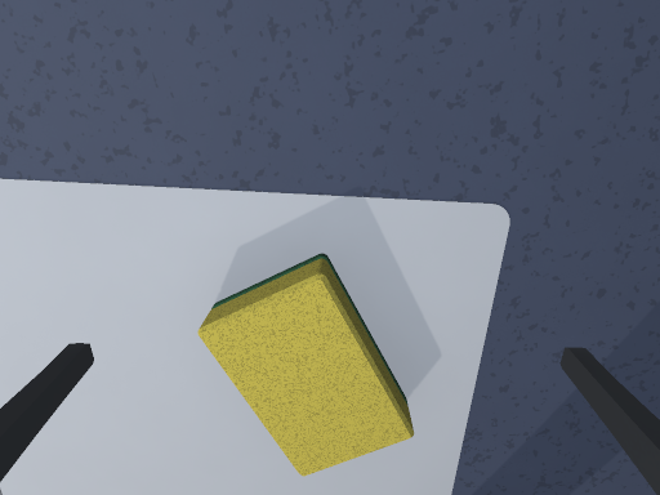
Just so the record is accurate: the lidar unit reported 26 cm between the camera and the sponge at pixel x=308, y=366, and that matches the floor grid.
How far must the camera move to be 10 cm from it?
16 cm
